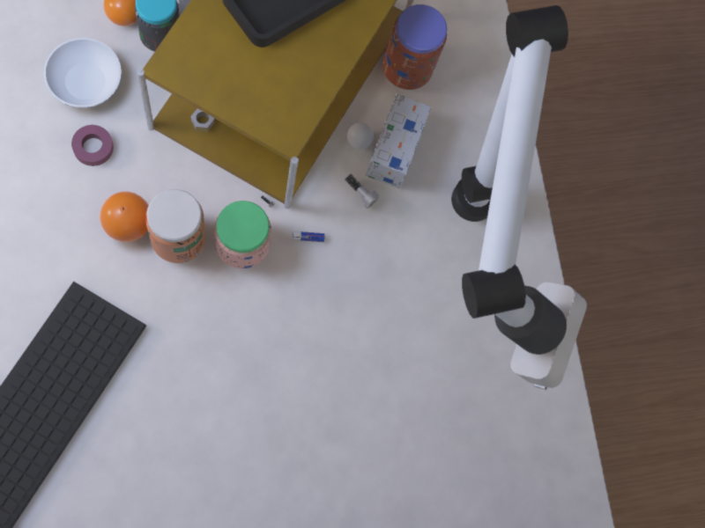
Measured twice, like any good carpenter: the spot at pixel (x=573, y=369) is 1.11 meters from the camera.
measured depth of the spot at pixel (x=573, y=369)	1.11 meters
